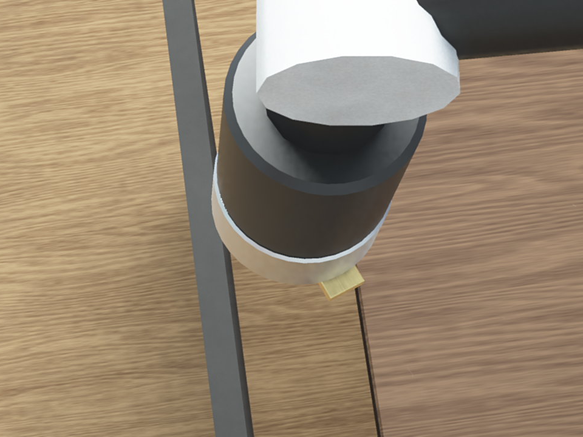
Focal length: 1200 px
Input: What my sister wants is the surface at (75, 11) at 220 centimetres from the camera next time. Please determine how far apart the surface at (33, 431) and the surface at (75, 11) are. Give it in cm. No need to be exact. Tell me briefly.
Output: approx 59 centimetres
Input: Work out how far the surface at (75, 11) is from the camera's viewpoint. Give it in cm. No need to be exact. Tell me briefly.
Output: 170 centimetres, roughly.
